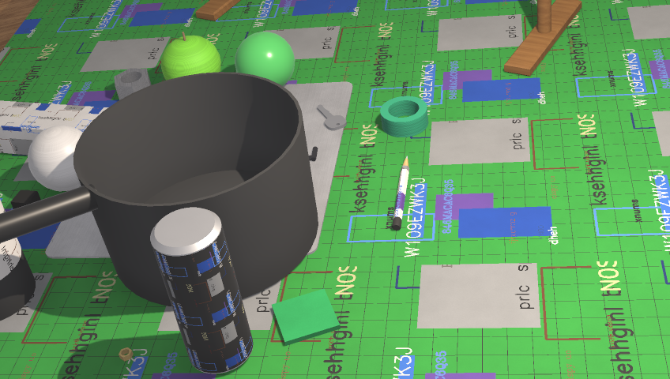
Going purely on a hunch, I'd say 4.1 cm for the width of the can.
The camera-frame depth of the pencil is 91.6 cm.
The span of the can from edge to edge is 5.2 cm.
